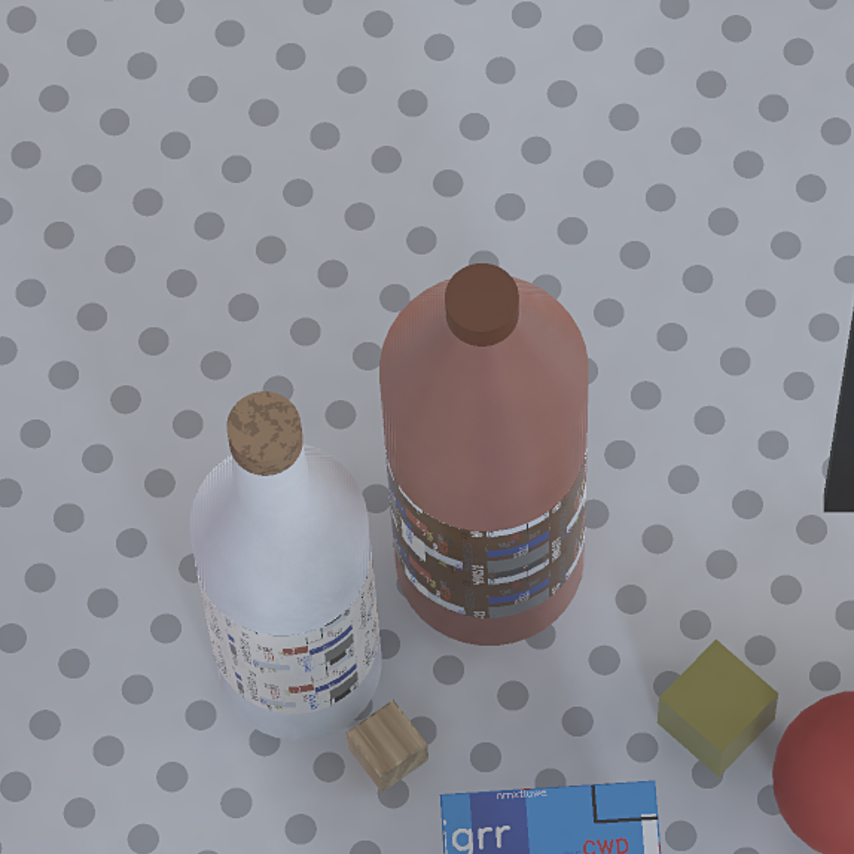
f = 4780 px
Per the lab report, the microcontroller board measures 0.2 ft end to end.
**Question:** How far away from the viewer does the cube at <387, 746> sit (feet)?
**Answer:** 7.1 ft

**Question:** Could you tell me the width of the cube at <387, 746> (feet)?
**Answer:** 0.1 ft

